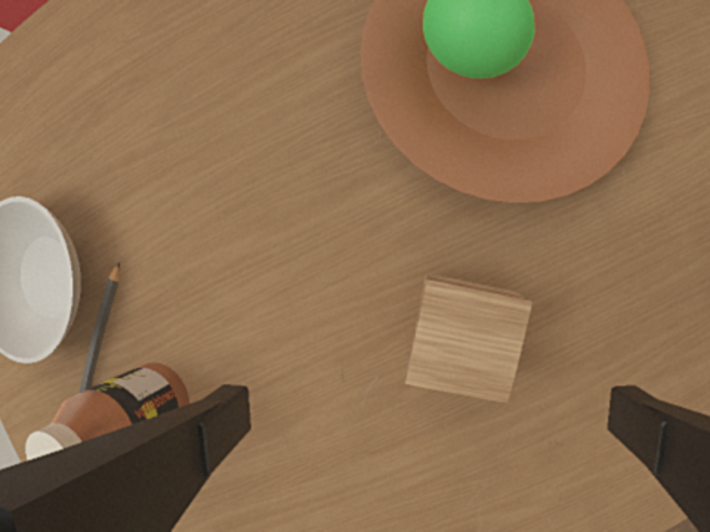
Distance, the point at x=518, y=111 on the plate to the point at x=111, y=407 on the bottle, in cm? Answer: 26
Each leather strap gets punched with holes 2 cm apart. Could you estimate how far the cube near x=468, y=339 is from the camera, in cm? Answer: 21
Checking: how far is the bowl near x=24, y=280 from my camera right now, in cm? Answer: 30
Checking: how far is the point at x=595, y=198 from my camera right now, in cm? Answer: 25
